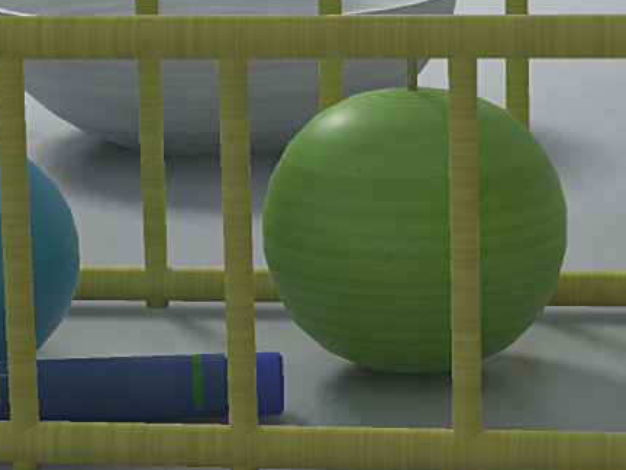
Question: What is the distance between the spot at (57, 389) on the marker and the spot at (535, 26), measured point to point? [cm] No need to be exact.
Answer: Roughly 14 cm in a straight line.

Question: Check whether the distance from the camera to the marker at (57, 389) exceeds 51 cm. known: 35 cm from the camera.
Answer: nope

